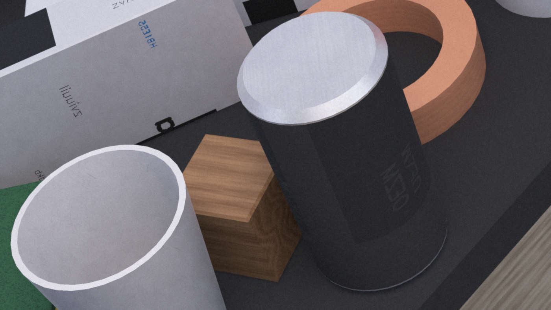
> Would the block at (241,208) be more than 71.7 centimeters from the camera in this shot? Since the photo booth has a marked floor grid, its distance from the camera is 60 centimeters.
No
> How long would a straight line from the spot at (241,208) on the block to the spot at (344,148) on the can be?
Roughly 7.8 centimeters
